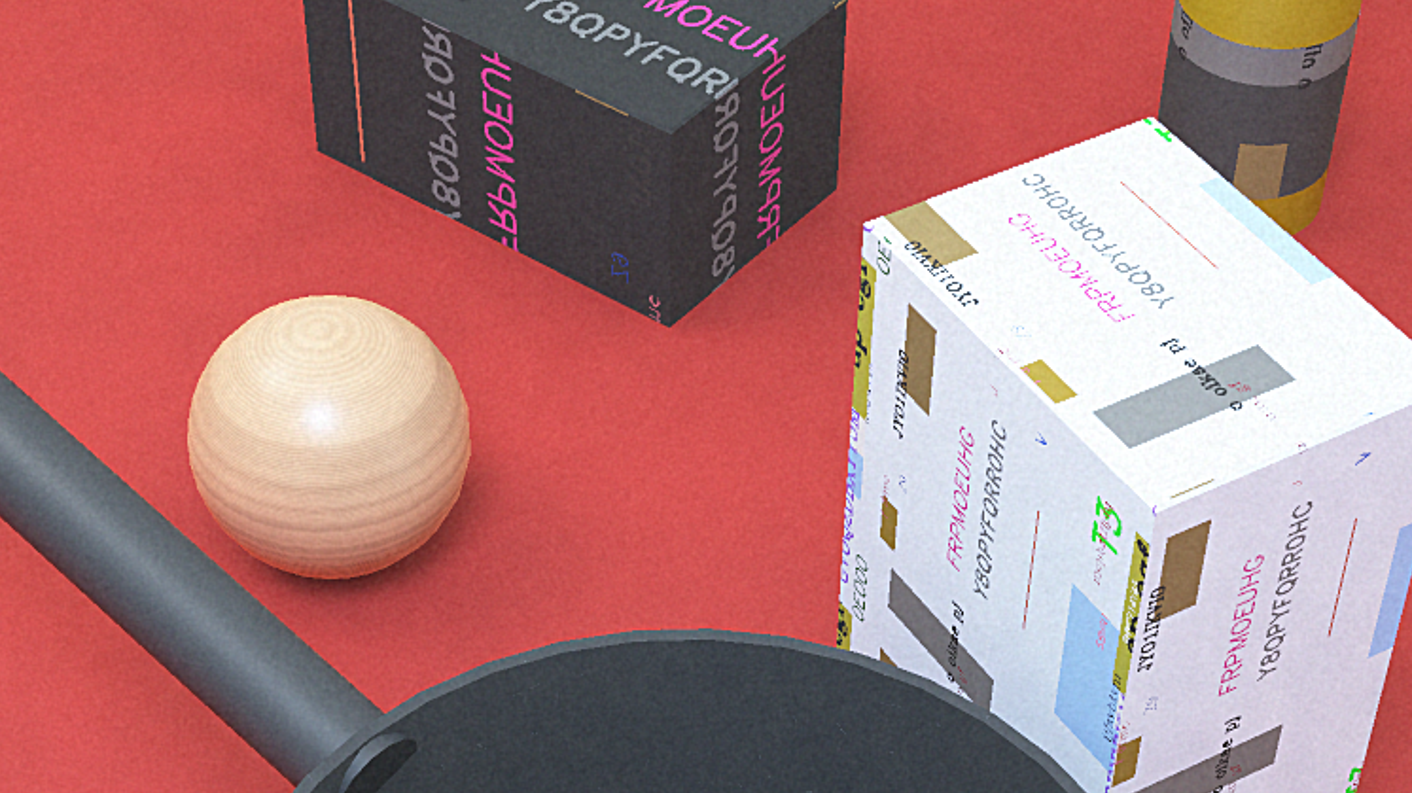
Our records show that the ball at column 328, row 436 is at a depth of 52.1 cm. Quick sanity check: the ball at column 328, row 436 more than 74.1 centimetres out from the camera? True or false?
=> False
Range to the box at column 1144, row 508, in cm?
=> 40.4
